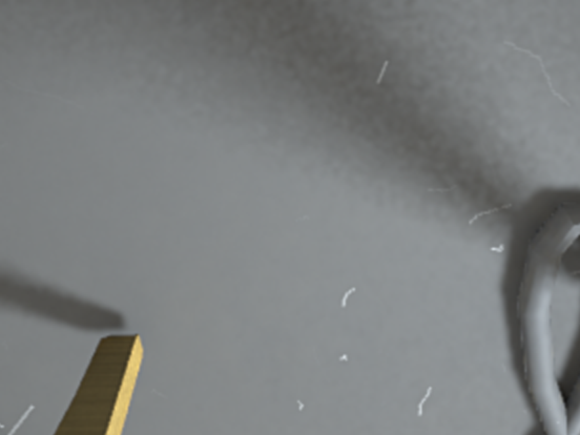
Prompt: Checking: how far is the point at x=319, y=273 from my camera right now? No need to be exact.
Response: 13 cm

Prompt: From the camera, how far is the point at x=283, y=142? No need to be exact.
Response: 11 cm

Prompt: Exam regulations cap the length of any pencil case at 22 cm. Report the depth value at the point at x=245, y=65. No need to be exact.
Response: 11 cm

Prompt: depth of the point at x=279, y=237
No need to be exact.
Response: 13 cm

